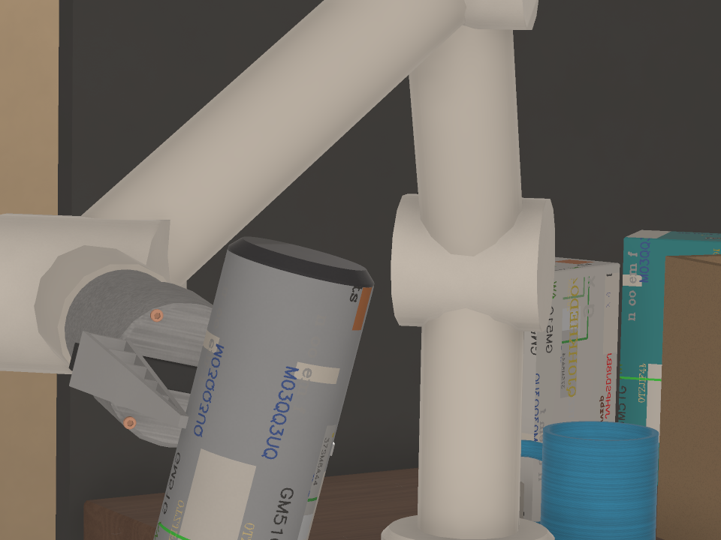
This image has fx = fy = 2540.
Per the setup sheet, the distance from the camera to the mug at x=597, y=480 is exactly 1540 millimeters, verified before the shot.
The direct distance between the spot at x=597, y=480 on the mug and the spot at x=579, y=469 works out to 13 millimeters.
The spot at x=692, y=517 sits 1641 millimeters from the camera.
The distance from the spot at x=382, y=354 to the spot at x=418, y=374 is 37 millimeters.
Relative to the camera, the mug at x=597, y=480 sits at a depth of 1540 millimeters.
